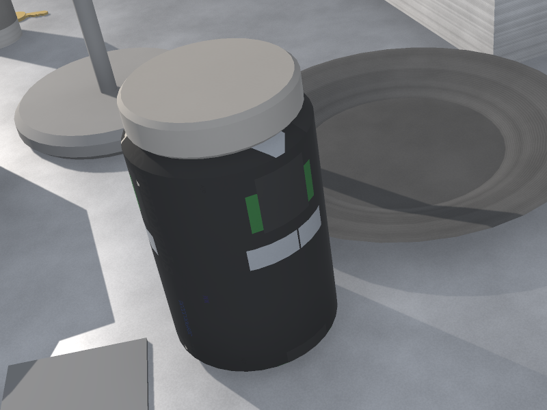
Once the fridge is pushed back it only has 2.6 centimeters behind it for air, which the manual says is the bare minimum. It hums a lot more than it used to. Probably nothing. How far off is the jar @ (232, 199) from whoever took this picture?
28.4 centimeters
